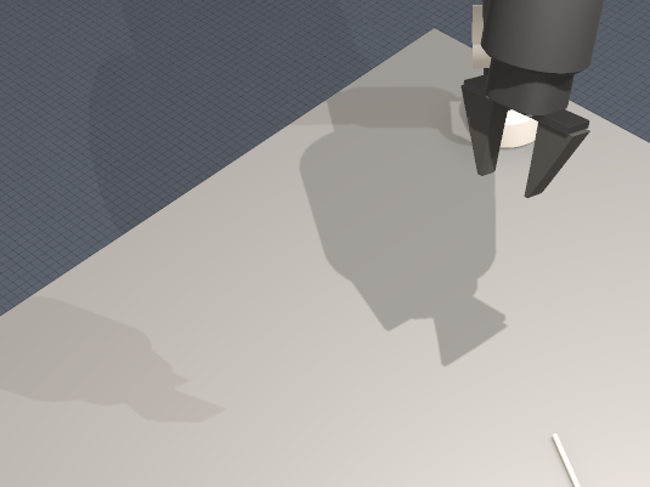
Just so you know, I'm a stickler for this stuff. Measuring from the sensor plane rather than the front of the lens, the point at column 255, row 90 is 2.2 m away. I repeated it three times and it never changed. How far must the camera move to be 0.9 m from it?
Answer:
1.3 m
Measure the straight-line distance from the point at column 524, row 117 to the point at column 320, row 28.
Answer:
~1.13 m
